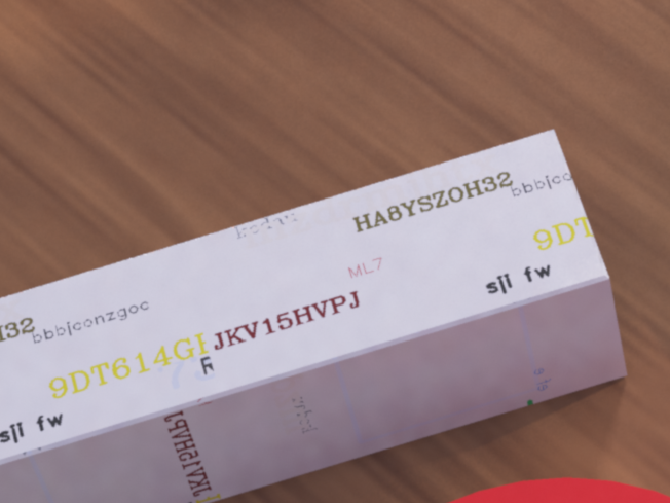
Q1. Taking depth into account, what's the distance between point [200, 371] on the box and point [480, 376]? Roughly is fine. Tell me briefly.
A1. 6 cm or so.

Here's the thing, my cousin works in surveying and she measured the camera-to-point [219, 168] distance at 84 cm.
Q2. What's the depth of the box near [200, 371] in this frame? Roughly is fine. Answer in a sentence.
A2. The depth is 76 cm.

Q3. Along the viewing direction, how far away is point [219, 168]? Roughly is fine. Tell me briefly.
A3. 84 cm.

